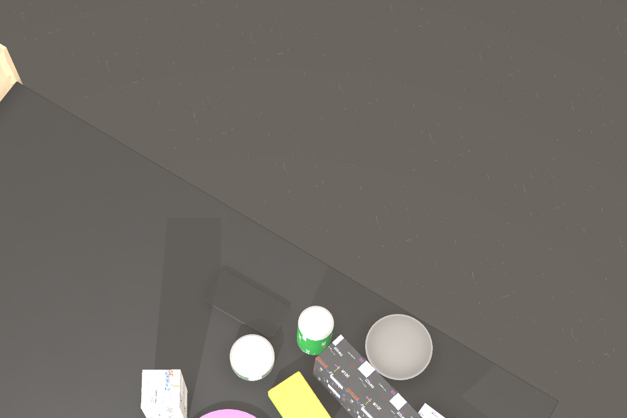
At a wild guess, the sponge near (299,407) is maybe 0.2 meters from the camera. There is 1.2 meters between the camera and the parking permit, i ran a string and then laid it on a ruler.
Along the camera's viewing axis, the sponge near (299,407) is 2.1 meters out.
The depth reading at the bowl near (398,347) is 2.2 meters.
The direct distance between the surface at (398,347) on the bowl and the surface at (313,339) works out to 0.2 meters.
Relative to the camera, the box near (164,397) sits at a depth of 1.9 meters.
